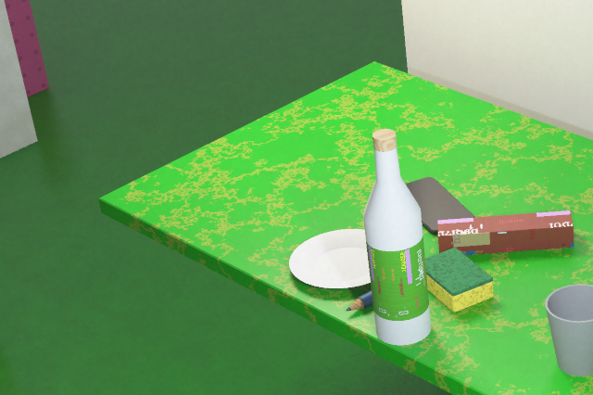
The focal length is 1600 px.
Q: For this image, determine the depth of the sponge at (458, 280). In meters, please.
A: approx. 2.24 m
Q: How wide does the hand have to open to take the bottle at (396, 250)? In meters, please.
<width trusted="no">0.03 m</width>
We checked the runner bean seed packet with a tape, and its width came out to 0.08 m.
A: approx. 0.07 m
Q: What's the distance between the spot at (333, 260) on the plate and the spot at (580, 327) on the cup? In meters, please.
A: approx. 0.48 m
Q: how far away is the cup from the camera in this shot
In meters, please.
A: approx. 2.03 m
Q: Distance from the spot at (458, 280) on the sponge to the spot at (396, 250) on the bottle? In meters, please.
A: approx. 0.17 m
